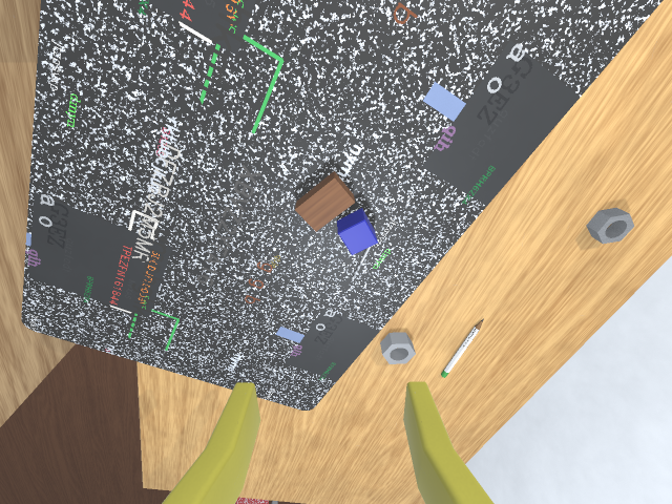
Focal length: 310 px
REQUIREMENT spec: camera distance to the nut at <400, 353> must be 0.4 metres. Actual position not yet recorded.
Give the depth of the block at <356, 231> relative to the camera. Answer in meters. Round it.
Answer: 0.3 metres
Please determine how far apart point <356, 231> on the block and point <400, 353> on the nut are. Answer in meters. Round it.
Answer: 0.21 metres
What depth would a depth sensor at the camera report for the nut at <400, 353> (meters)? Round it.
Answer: 0.42 metres
